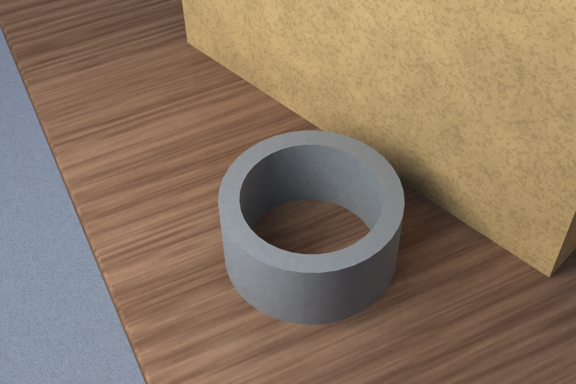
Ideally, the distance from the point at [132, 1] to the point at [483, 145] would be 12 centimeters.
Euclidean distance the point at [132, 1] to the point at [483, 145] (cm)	31.6
